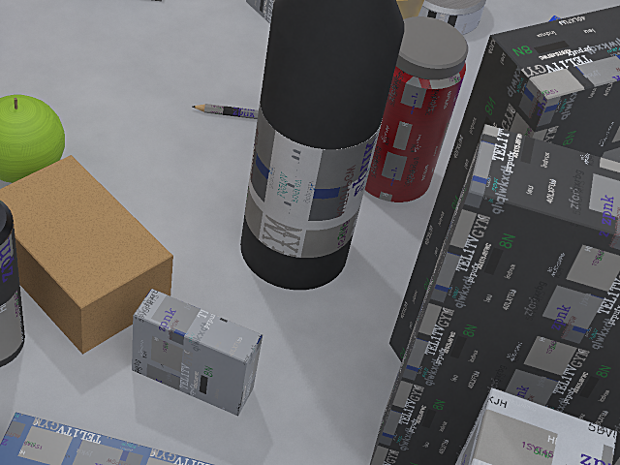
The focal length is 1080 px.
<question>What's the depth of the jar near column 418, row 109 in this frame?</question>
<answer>~84.2 centimetres.</answer>
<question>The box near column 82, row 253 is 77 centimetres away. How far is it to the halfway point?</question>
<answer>38.5 centimetres.</answer>
